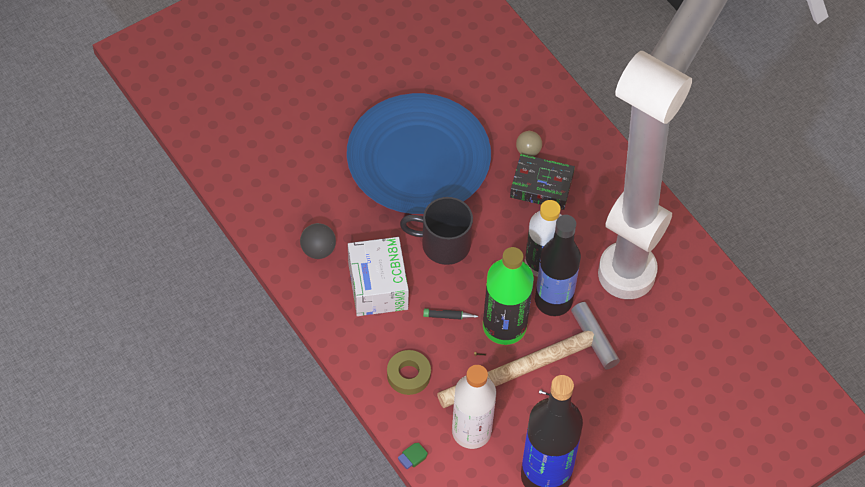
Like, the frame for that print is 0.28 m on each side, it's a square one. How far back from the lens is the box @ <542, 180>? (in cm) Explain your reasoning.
True size: about 9.1 cm
Edge pixels: (515, 175), (569, 188)
Size in pixels = sqrt((569 - 515)^2 + (188 - 175)^2) = 56 px
Focal length: about 1890 px
Distance from the camera = focal length * true size / size in pixels = 1890 * 9.1 / 56 = 307.1 cm
